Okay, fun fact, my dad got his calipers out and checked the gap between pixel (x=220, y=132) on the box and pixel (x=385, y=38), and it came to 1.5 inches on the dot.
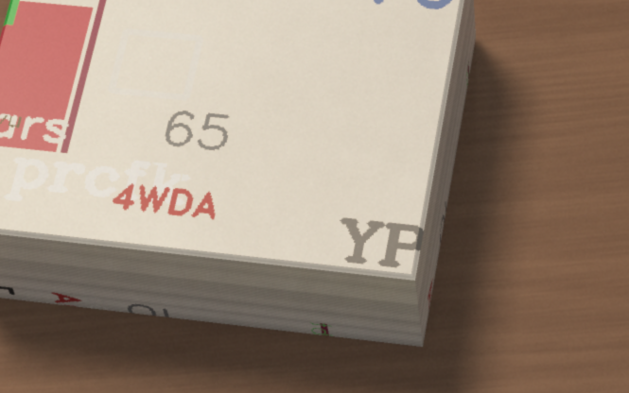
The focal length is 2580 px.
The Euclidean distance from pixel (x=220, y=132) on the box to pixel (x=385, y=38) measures 1.5 inches.
